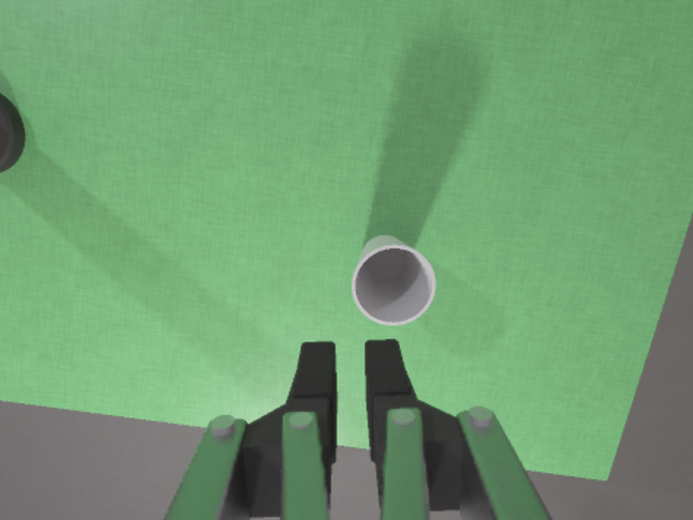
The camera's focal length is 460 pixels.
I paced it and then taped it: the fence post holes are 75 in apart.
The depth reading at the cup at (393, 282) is 19.4 in.
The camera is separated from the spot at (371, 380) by 4.2 in.
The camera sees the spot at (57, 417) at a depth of 51.6 in.
